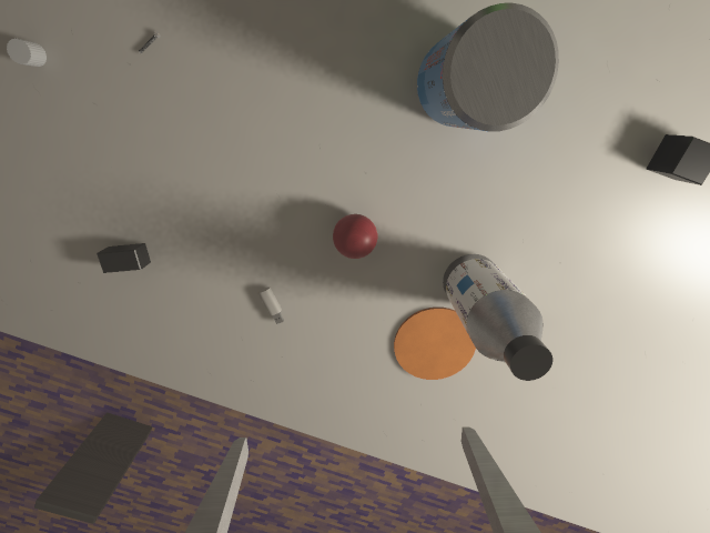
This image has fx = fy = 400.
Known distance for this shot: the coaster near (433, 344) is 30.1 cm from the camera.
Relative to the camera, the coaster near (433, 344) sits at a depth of 30.1 cm.
